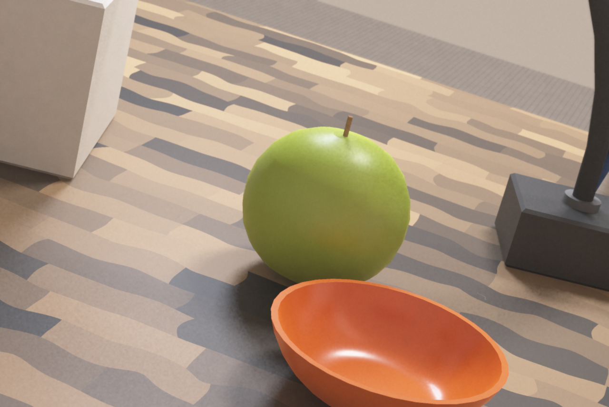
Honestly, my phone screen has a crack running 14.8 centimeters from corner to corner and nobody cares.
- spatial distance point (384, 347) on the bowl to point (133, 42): 46.3 centimeters
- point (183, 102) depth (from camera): 85.8 centimeters
